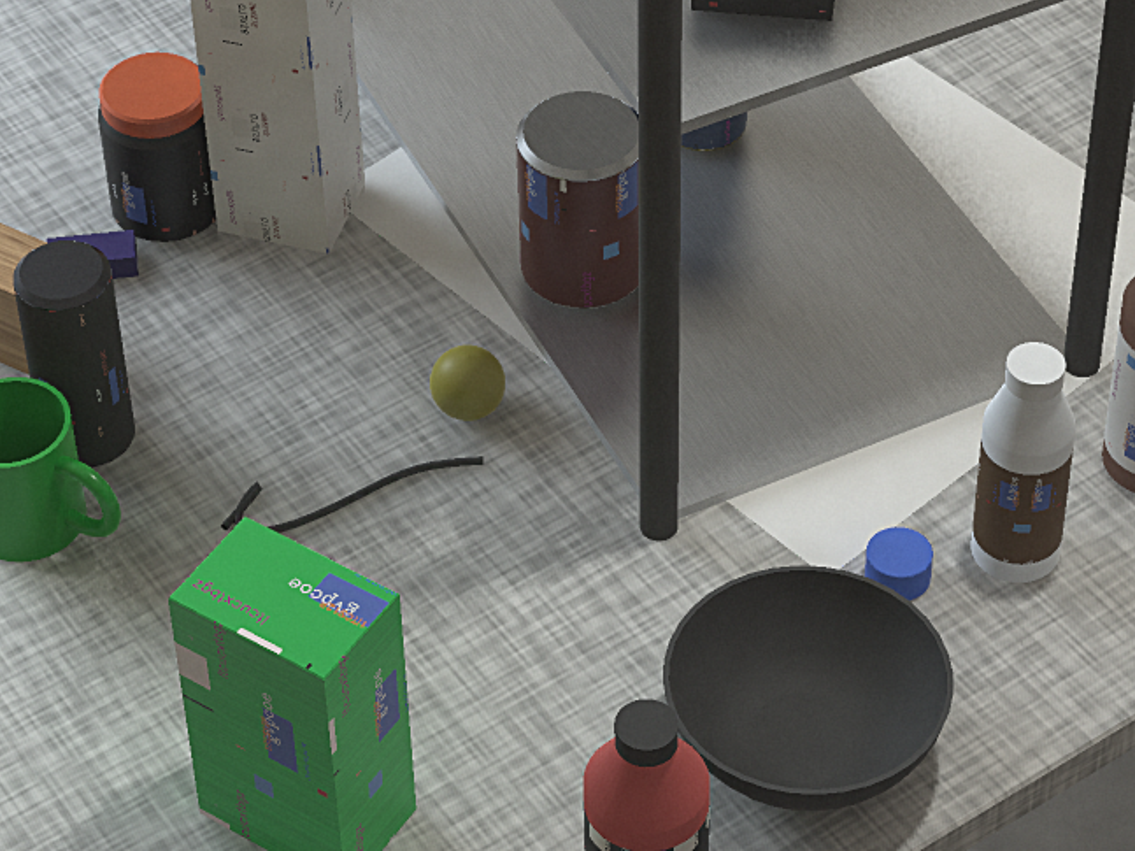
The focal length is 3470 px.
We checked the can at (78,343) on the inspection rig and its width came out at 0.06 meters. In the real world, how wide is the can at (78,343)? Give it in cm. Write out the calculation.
Physical span ≈ 6.0 cm (as stated)
So the width is 6.0 cm.
